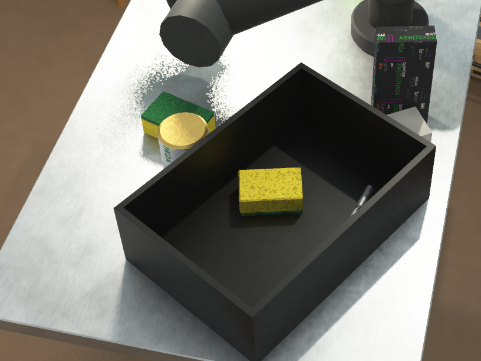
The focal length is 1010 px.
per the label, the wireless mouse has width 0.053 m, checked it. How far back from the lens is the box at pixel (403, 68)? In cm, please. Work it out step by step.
Physical size ≈ 9.1 cm
Edges: (373, 70), (433, 74)
Size in pixels = √((433 - 373)² + (74 - 70)²) = 60 px
Distance = focal length · physical size / size in pixels = 1010 · 9.1 / 60 = 153.2 cm
